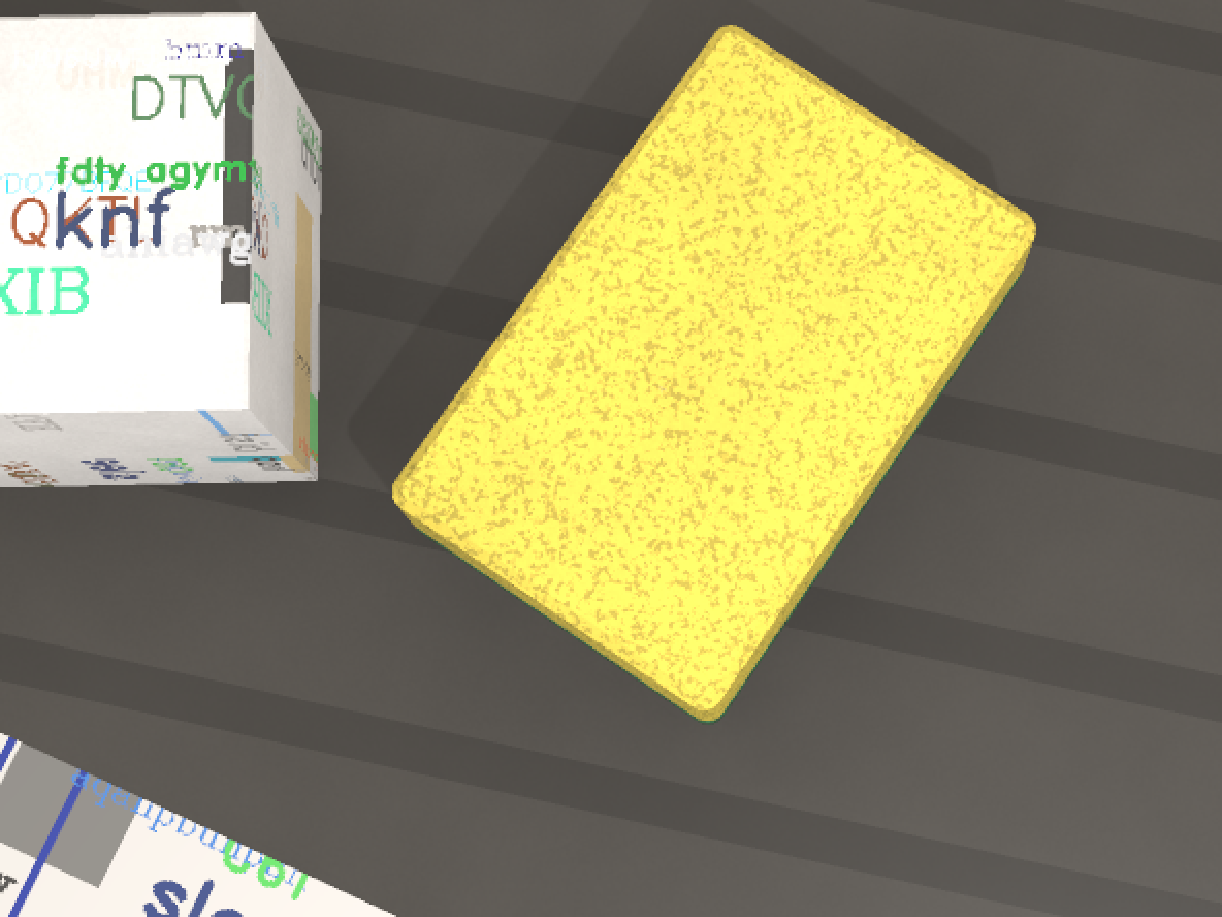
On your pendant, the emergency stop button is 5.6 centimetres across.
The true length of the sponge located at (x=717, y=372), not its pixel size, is 10.6 centimetres.
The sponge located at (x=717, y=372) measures 7 centimetres across.
